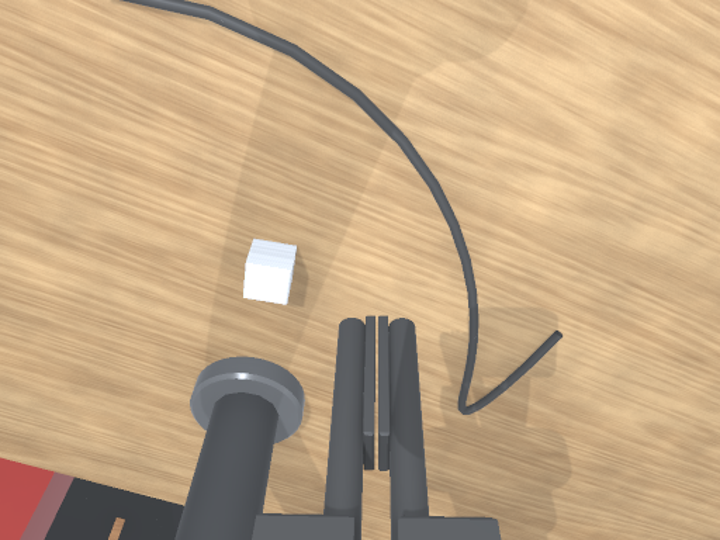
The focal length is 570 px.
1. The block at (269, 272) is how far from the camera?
35.6 cm
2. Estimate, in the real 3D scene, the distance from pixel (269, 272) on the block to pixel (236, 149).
7.6 cm
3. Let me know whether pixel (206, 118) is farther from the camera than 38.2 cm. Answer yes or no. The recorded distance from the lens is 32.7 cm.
no
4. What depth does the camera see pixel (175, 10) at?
28.6 cm
